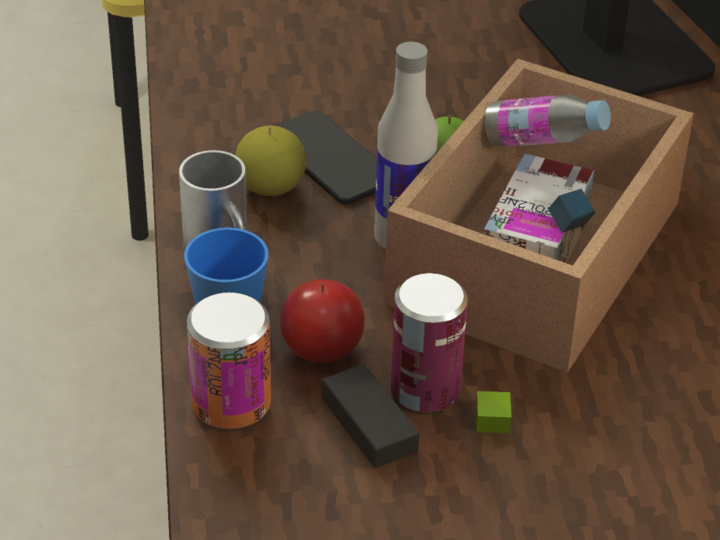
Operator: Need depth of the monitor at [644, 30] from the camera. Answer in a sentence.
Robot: Along the camera's viewing axis, the monitor at [644, 30] is 2.12m out.
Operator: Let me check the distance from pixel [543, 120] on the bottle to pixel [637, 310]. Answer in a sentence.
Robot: A straight line from pixel [543, 120] on the bottle to pixel [637, 310] would be 0.21m long.
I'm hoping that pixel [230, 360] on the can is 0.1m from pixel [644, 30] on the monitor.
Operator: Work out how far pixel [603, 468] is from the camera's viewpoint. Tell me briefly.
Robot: The depth of pixel [603, 468] is 1.58m.
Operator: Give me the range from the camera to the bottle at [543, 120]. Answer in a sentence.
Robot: Seen from the camera, the bottle at [543, 120] lies at a depth of 1.75m.
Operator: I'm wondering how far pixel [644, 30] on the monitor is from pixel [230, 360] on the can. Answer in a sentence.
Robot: Measured point to point, pixel [230, 360] on the can and pixel [644, 30] on the monitor are 0.82m apart.
